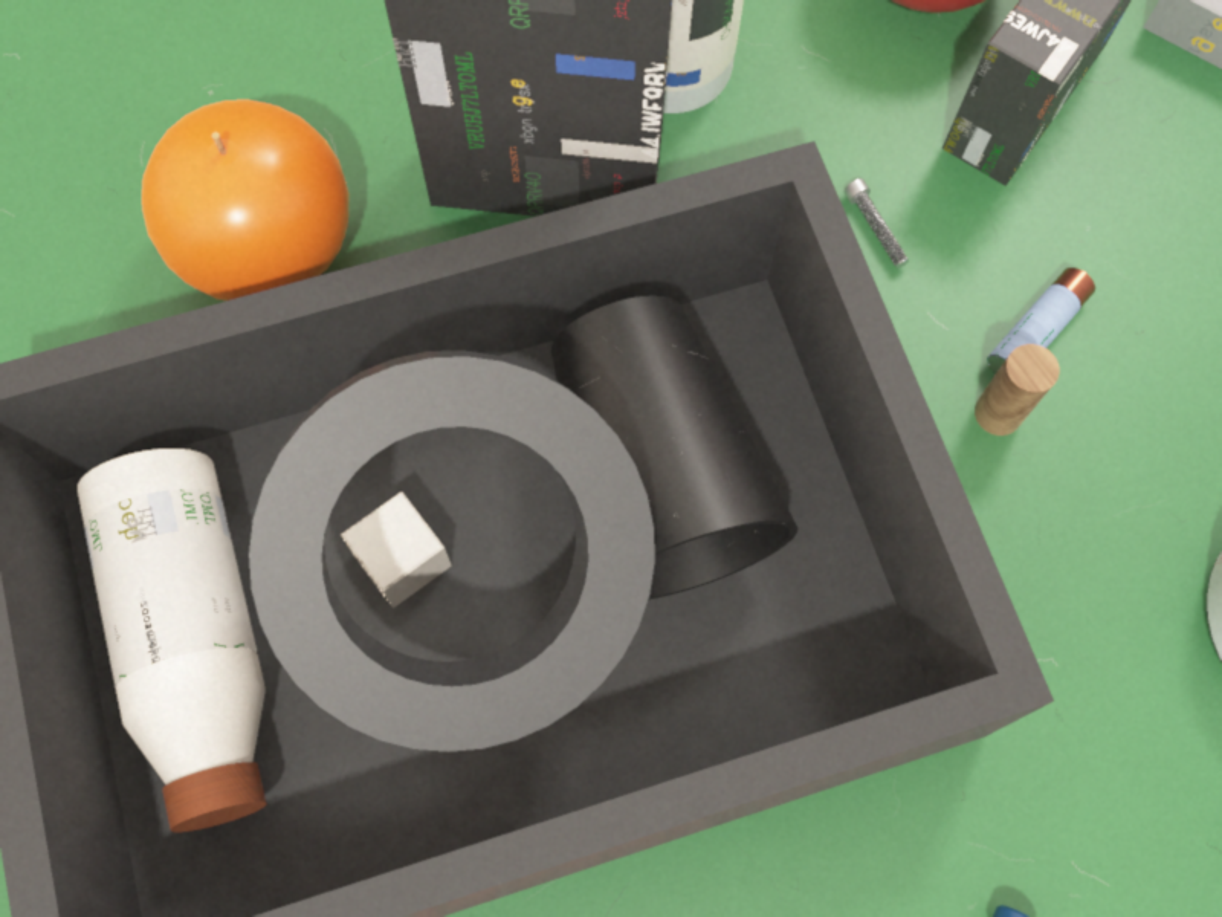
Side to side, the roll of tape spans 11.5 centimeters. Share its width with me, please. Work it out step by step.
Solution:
True size ≈ 11.5 cm, as given
So the width is 11.5 cm.
